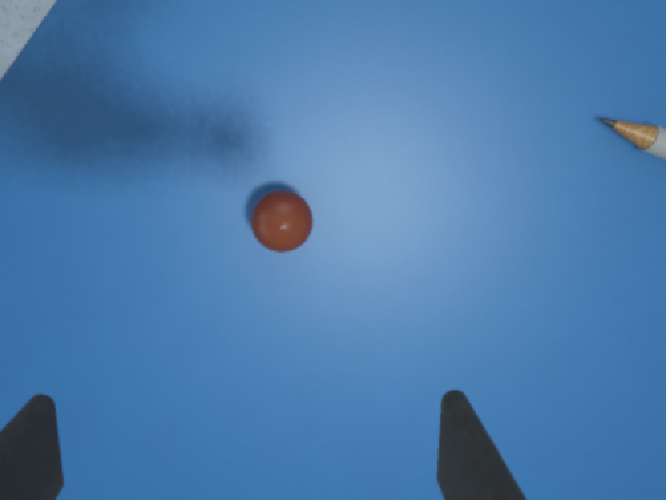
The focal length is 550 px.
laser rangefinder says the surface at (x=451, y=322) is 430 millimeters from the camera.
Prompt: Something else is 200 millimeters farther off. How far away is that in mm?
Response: 630 millimeters

